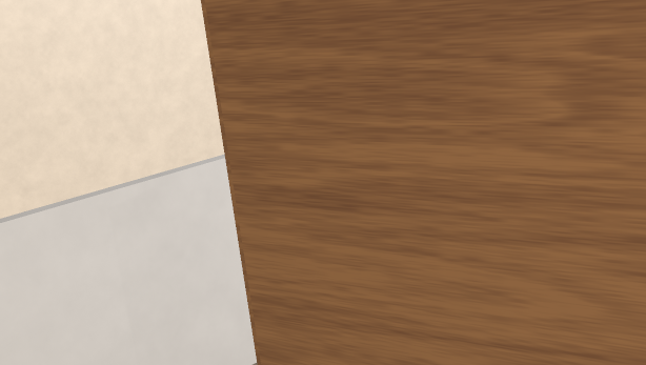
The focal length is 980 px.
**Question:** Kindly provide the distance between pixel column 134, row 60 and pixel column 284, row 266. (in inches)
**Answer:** 116.1 inches.

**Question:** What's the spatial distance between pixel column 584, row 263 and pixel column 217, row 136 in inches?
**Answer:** 128.9 inches.

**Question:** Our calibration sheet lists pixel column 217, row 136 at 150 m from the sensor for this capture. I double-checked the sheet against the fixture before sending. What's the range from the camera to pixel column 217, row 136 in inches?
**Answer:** Roughly 149.6 inches. The 150 m figure must have the wrong number or unit.

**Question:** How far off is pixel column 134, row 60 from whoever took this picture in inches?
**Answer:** 140.7 inches.

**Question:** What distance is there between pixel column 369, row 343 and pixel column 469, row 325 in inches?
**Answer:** 3.6 inches.

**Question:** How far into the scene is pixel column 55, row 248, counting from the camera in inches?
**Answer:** 42.3 inches.

